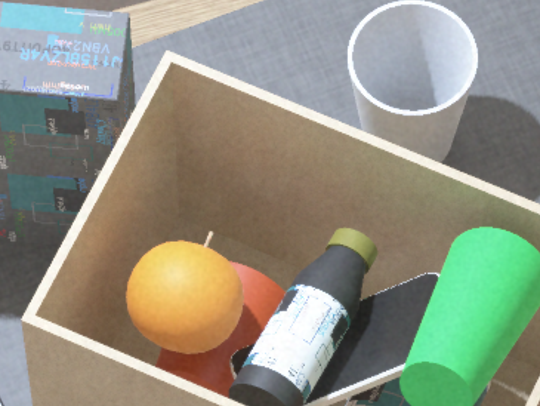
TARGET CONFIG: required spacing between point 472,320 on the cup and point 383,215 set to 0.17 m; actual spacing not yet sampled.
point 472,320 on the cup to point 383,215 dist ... 0.16 m
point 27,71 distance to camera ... 2.65 m
